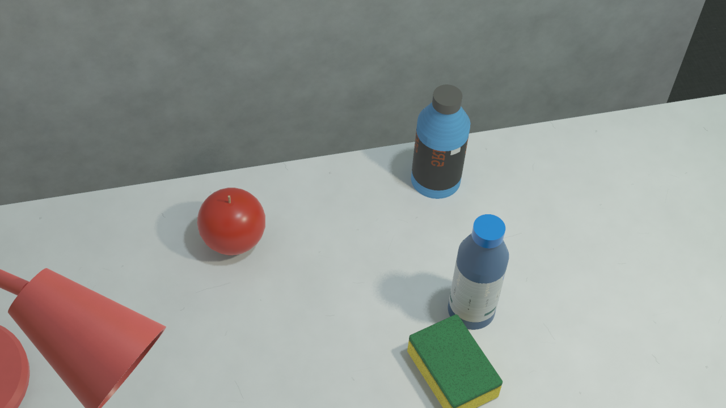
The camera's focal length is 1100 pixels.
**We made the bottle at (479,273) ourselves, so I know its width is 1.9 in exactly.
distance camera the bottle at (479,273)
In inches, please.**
About 41 in.

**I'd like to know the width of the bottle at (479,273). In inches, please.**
1.9 in.

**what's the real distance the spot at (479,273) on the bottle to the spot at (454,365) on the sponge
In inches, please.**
About 3.7 in.

